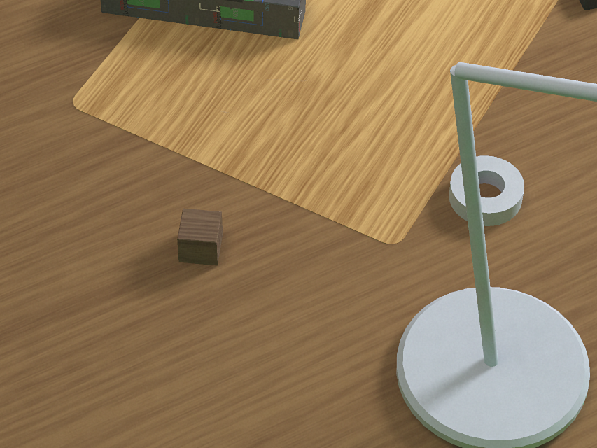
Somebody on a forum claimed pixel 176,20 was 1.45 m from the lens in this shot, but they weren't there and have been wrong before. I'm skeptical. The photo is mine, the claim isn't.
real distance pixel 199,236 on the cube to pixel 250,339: 0.1 m
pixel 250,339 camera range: 1.63 m
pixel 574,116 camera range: 1.79 m
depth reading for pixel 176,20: 1.86 m
